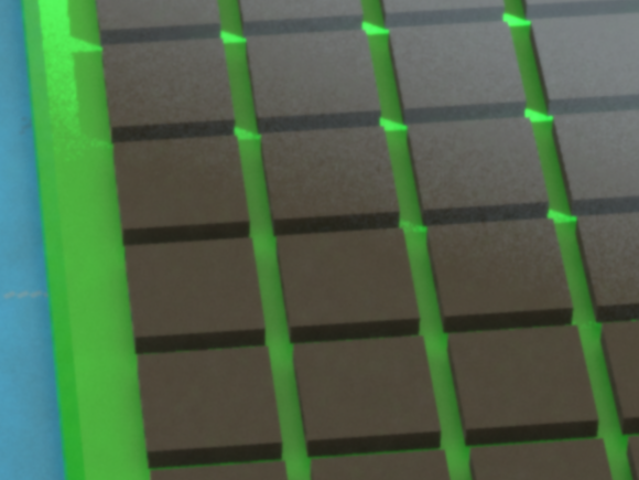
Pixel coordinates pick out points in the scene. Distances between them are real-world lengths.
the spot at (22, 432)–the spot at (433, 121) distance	68 mm
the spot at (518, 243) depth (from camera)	484 mm
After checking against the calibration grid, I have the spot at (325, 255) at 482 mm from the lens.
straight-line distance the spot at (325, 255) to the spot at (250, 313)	14 mm
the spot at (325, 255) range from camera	482 mm
